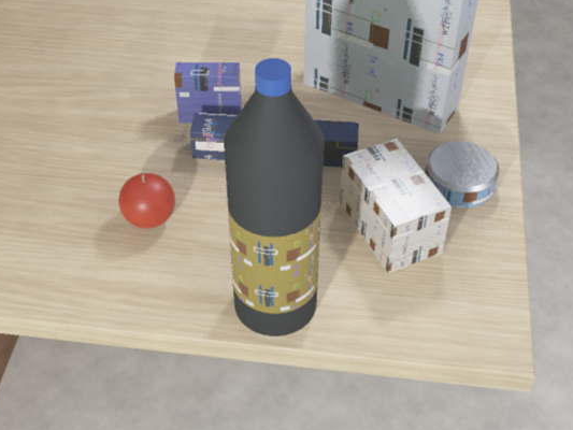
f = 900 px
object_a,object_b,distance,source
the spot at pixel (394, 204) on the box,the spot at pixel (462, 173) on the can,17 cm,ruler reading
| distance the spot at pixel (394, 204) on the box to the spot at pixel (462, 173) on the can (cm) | 17 |
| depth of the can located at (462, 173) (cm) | 133 |
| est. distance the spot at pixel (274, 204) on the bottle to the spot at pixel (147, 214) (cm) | 32 |
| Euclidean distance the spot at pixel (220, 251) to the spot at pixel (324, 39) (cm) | 40 |
